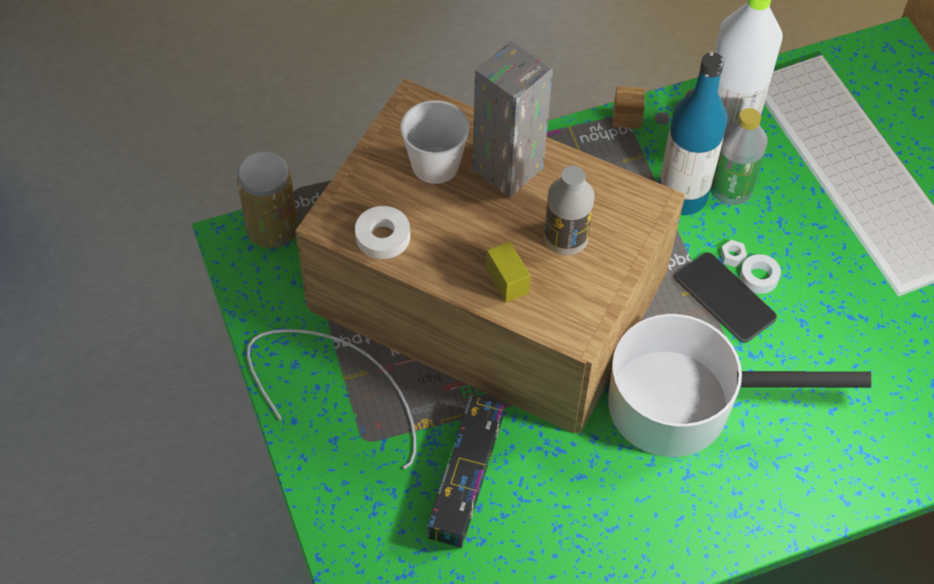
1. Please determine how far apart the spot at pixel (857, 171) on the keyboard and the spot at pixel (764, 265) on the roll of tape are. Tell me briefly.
Around 0.23 meters, point to point.
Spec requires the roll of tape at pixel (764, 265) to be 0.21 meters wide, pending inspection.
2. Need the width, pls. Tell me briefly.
Close to 0.05 meters.
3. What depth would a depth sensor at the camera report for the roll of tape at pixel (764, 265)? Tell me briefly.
The camera is 2.16 meters from the roll of tape at pixel (764, 265).
